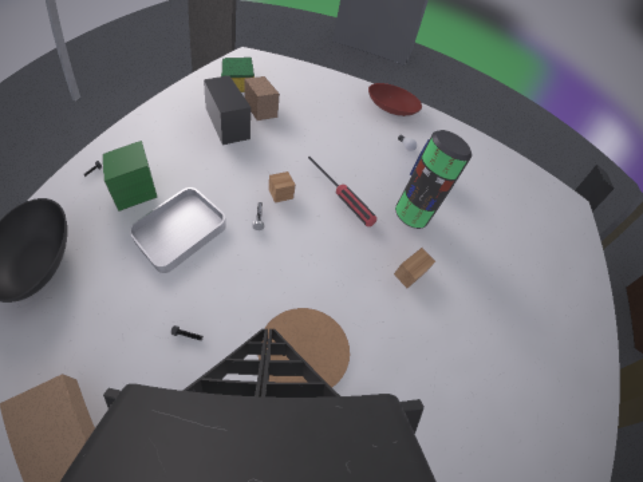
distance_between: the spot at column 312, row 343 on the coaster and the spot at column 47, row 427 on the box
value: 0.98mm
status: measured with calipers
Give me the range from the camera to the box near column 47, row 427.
158mm
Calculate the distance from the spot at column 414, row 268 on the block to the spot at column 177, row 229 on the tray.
283mm
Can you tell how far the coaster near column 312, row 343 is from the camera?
293mm
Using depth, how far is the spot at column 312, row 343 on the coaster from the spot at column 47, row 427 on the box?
Roughly 280mm. The 0.98mm figure must have the wrong number or unit.
